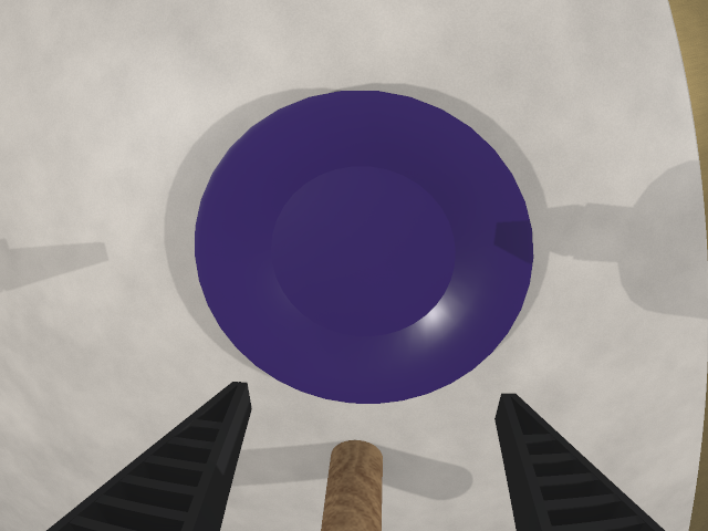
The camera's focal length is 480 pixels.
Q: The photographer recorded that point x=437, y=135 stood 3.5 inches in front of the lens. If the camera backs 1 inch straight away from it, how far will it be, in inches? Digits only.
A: 4.5
